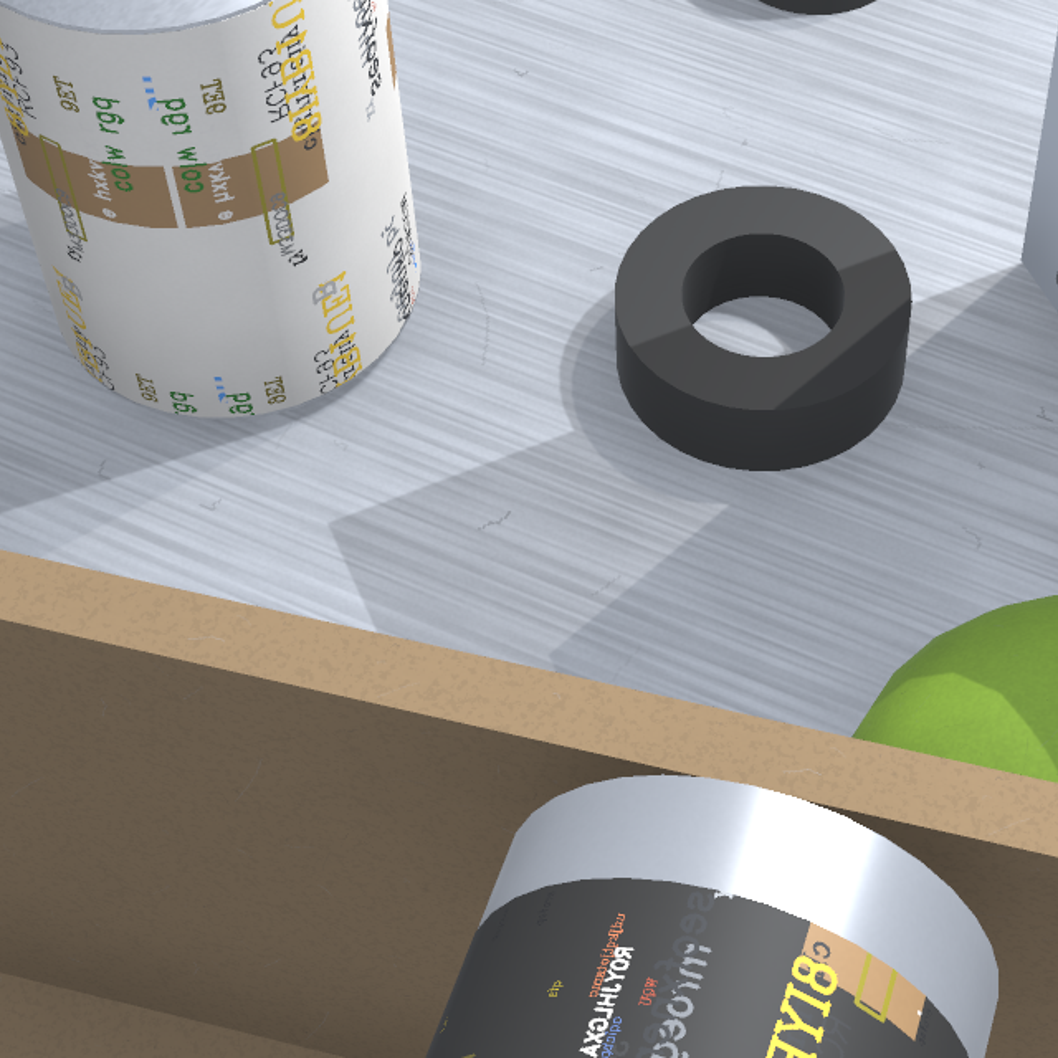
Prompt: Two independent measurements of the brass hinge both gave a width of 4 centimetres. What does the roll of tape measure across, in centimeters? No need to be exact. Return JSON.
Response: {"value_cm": 6}

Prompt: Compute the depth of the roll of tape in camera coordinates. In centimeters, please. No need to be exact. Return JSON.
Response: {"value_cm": 51}

